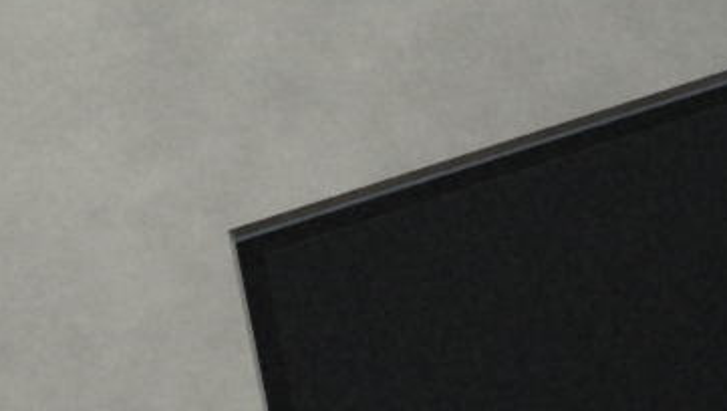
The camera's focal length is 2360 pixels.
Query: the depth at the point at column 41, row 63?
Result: The camera is 103.6 cm from the point at column 41, row 63.
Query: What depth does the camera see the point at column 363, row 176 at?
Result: I'd estimate 101.5 cm.
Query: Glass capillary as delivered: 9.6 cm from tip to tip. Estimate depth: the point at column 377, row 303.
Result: It's 81.9 cm away.
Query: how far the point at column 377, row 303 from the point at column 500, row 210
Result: 5.3 cm
